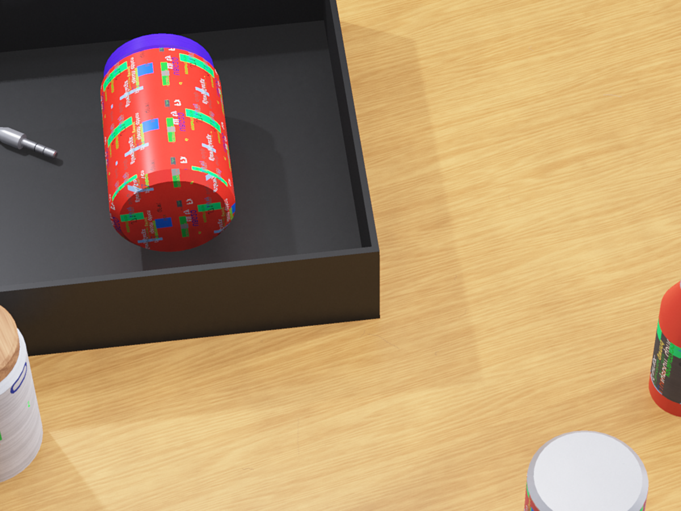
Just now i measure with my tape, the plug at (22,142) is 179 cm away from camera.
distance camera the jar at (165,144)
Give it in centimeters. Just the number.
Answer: 167
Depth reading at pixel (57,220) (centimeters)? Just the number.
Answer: 175
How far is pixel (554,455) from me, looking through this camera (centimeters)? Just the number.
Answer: 147
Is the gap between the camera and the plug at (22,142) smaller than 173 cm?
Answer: No.
